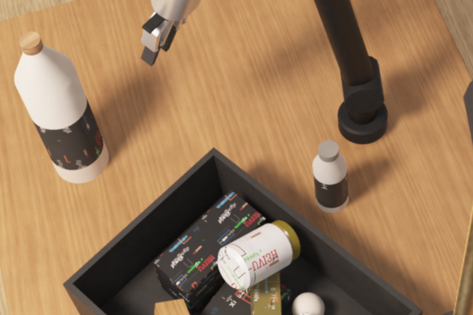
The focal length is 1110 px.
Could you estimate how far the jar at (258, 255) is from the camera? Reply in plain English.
Maybe 5 feet.
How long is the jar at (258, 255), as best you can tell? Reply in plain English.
About 0.4 feet.
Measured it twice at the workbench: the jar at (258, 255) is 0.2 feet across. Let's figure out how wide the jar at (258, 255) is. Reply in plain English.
No need to estimate: it's 0.2 feet.
